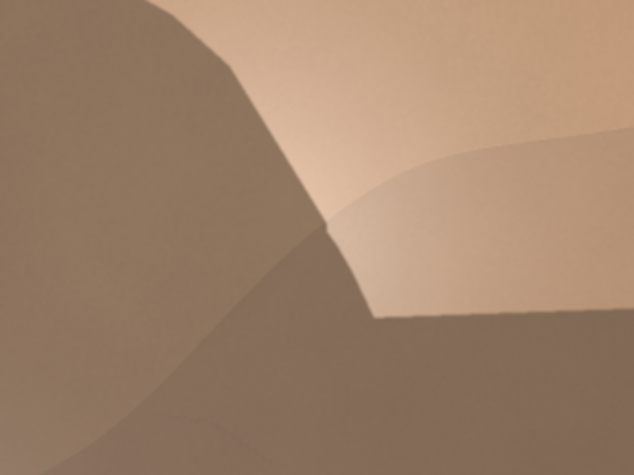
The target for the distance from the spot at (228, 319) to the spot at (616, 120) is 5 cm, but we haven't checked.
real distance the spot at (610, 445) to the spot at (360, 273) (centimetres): 4
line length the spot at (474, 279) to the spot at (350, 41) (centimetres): 3
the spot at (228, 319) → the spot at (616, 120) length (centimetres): 6
